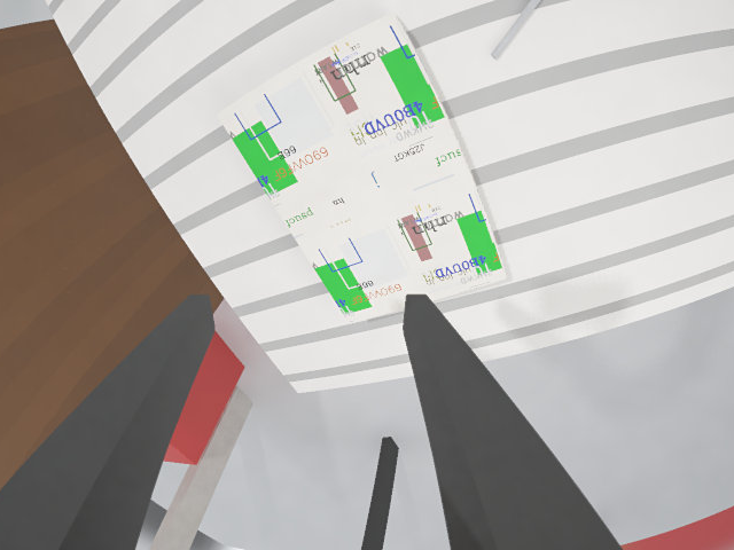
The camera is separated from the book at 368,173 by 236 millimetres.
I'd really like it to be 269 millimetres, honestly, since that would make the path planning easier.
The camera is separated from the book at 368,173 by 236 millimetres.
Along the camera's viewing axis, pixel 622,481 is 1819 millimetres out.
